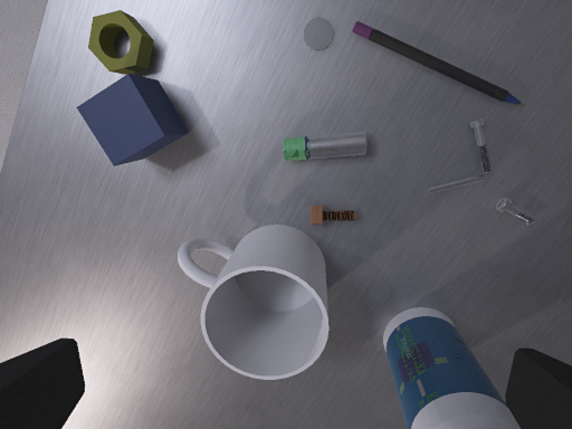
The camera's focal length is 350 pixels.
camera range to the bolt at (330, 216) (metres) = 0.293
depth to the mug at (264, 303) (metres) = 0.33
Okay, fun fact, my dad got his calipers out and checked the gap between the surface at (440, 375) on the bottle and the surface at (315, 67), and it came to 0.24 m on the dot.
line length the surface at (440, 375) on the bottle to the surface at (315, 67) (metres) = 0.24
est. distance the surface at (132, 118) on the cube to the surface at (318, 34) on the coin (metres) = 0.15
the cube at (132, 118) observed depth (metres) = 0.244
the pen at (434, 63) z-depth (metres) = 0.253
